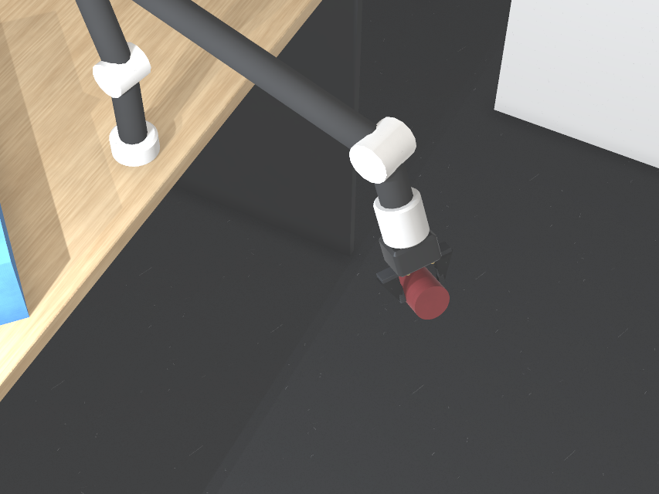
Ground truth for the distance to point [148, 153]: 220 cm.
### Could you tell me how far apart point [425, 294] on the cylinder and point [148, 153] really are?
Straight line: 64 cm.

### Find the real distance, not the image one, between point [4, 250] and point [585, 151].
Straight line: 232 cm.

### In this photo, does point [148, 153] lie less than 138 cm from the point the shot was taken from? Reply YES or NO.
NO

